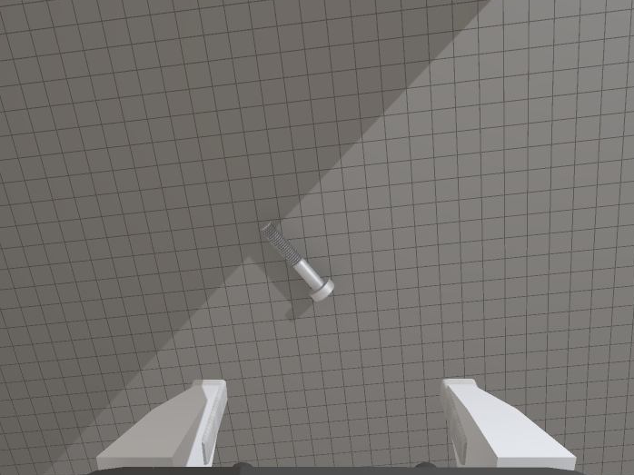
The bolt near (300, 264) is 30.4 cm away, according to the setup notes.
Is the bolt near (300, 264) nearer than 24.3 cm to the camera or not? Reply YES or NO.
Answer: NO
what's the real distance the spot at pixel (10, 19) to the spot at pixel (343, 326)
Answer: Straight line: 25.6 cm.
